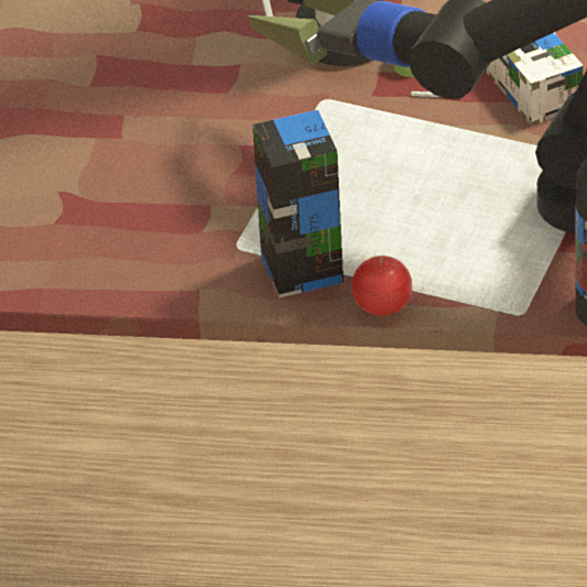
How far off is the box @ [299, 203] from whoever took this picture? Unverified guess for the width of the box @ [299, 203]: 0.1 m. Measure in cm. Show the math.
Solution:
True size ~ 9.1 cm
Edge pixels: (257, 206), (340, 201)
Apparent size = sqrt((340 - 257)**2 + (206 - 201)**2) = 83 px
Focal length ~ 4020 px
Distance = focal length * true size / apparent size = 4020 * 9.1 / 83 = 440.7 cm
